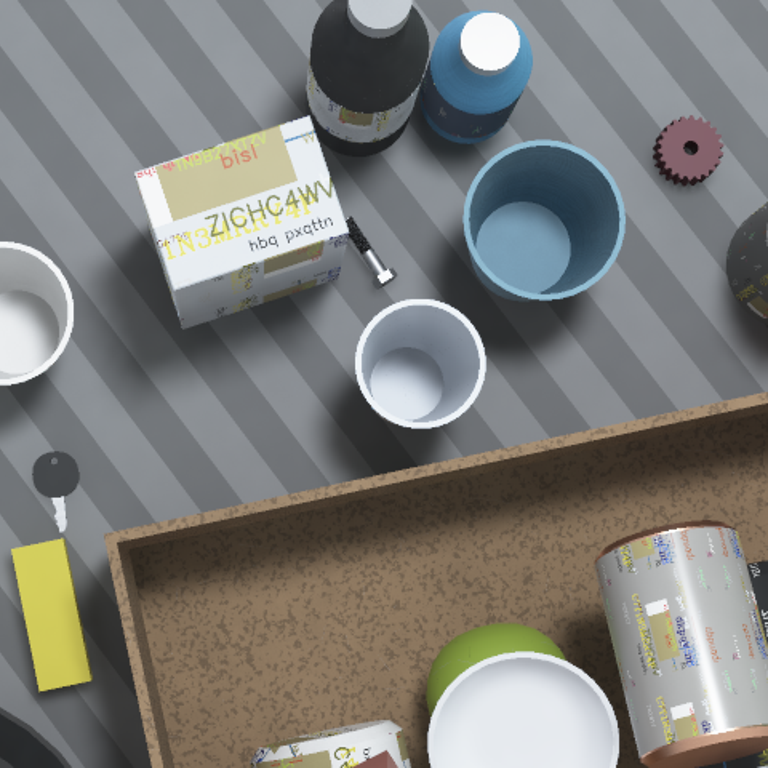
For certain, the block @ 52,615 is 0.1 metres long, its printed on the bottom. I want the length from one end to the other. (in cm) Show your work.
True span ≈ 10.0 cm (your figure)
So the length is 10.0 cm.
